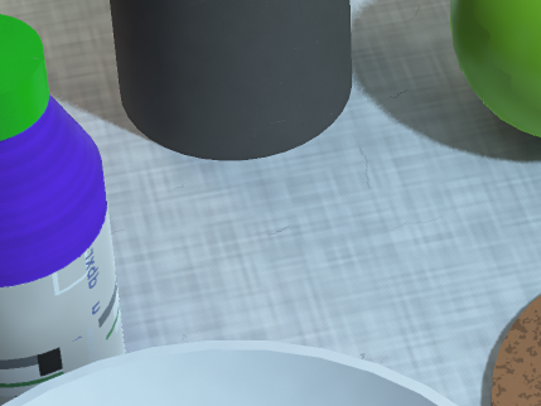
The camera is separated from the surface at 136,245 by 65.1 centimetres.
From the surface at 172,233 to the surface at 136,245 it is 1 centimetre.
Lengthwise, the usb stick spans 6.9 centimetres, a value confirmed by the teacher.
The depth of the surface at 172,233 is 65.3 centimetres.
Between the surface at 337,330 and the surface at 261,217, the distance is 4.8 centimetres.
